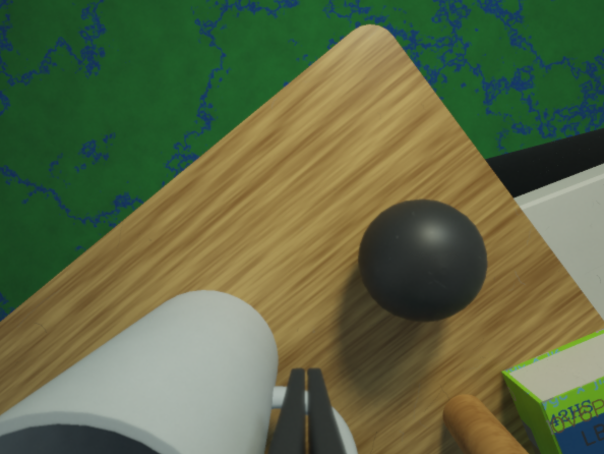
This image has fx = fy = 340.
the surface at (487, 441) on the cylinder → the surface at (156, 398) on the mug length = 15.2 cm
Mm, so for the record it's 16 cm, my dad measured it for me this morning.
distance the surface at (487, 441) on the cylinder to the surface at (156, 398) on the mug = 16 cm
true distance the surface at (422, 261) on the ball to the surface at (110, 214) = 88.6 cm
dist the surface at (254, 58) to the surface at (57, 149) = 53.1 cm
